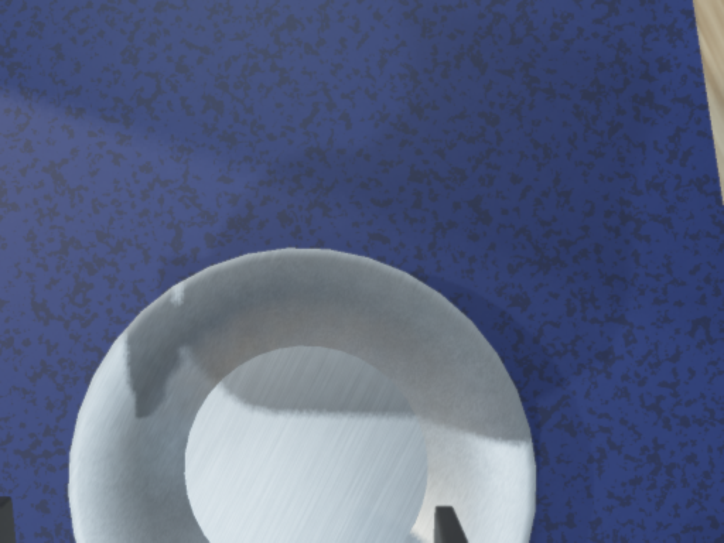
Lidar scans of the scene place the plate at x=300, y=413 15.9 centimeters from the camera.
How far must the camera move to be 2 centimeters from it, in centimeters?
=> 13.9 centimeters.
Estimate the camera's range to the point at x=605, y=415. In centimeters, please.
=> Approximately 16.1 centimeters.
